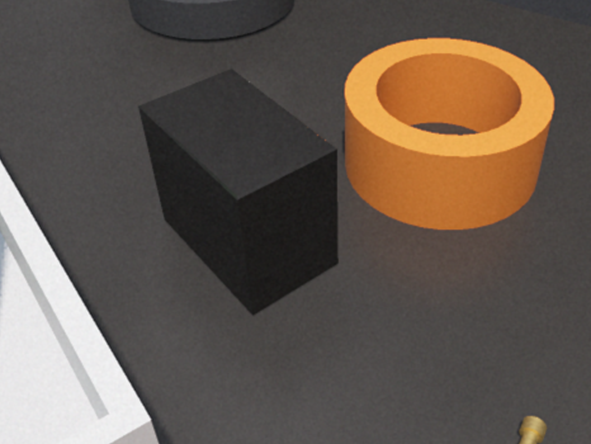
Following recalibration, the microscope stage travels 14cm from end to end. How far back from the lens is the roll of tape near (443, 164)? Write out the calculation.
Real span ≈ 10.1 cm
Edge pixels: (345, 133), (547, 133)
Span in the image = 547 - 345 = 202 px
Focal length ≈ 720 px
Distance from the camera = focal length · real span / span in the image = 720 · 10.1 / 202 = 36.0 cm
